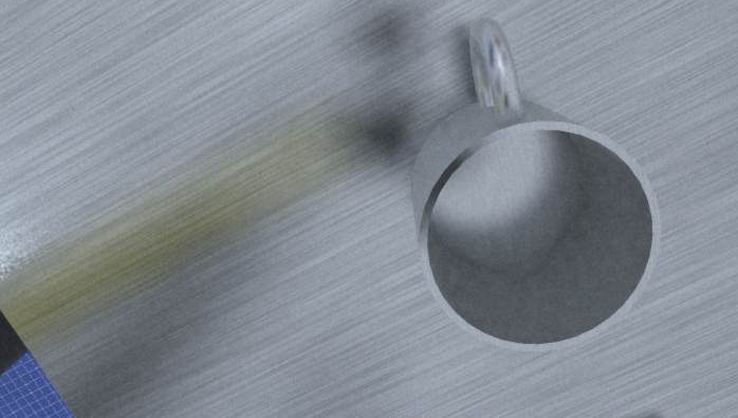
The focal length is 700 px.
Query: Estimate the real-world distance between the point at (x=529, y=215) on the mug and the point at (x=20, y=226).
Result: Approximately 250 millimeters
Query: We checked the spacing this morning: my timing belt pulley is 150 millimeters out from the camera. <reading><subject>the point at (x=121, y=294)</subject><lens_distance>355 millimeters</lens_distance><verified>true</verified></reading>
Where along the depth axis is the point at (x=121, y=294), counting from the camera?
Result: 355 millimeters
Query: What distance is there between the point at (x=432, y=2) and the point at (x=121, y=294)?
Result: Approximately 210 millimeters
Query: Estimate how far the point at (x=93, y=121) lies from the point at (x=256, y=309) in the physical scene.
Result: Approximately 121 millimeters
